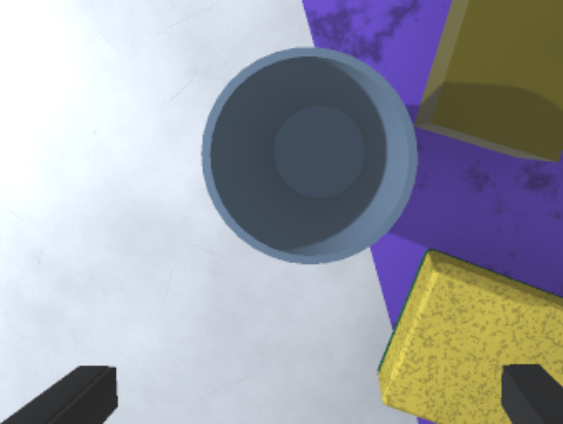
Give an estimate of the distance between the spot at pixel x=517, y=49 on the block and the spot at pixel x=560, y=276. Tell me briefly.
Just about 128 mm.
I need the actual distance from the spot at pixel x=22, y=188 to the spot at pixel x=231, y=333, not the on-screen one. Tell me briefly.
128 mm or so.
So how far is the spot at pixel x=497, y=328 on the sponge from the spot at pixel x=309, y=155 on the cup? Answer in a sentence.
My estimate is 122 mm.
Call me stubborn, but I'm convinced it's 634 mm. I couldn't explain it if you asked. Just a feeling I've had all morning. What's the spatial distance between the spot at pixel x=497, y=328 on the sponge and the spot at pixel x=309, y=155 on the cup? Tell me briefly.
About 122 mm apart.
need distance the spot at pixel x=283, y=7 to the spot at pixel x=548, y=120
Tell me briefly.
Roughly 137 mm.
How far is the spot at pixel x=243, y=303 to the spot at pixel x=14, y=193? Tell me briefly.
About 127 mm apart.
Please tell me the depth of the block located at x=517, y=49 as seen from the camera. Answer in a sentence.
Its depth is about 214 mm.
